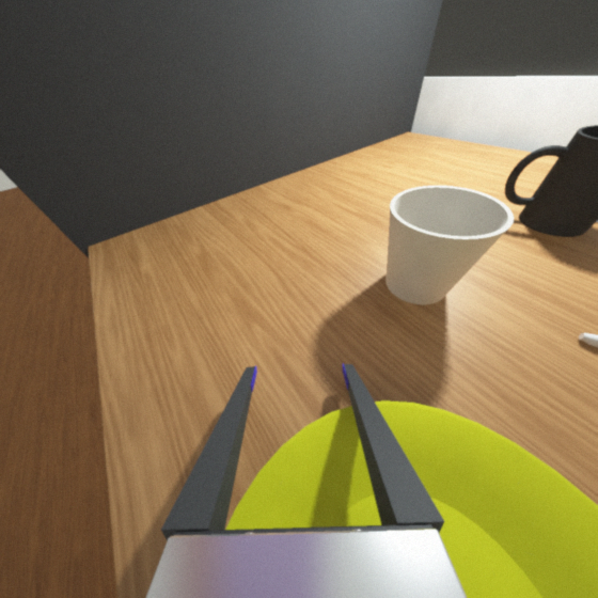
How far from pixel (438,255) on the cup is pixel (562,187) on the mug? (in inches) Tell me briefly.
About 8.9 inches, straight-line.
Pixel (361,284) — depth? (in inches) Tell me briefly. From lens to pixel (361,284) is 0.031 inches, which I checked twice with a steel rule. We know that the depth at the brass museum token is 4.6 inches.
That 0.031 inches doesn't fit this picture. I'd estimate 9.7 inches.
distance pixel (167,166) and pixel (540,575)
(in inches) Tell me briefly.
~20.8 inches
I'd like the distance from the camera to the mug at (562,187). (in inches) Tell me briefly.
I'd estimate 9.8 inches.
